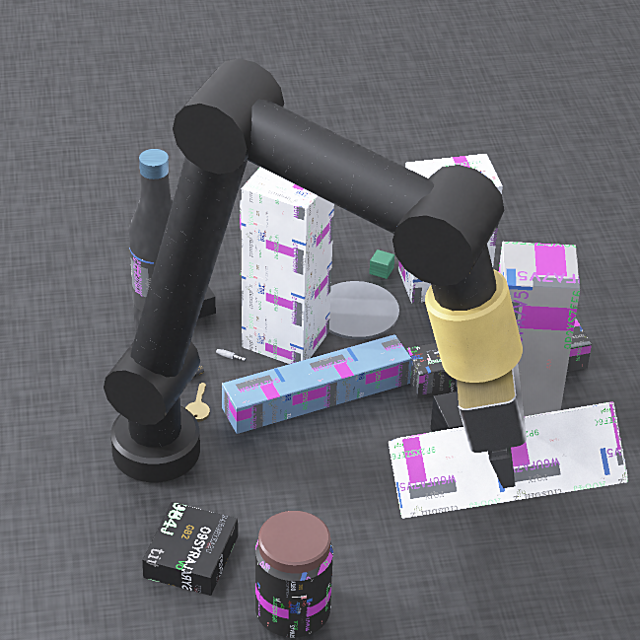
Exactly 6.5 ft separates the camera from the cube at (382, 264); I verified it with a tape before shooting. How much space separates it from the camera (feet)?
6.5
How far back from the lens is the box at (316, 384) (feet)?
5.9
